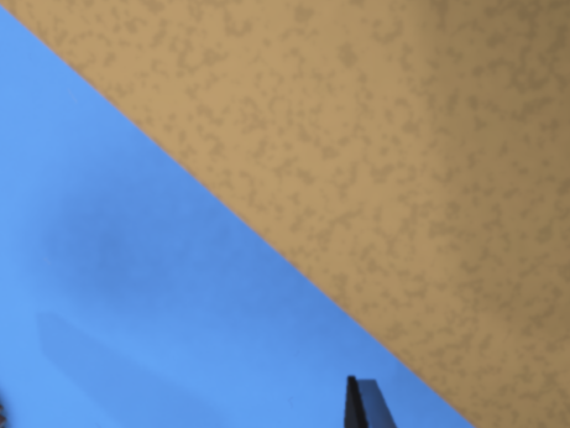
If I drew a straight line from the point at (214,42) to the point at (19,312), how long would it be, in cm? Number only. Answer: 15.6
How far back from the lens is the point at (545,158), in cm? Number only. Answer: 4.2
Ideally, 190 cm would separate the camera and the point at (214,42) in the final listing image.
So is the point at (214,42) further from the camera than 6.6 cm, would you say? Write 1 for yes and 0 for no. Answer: 0
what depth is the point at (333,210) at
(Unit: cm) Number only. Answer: 4.6
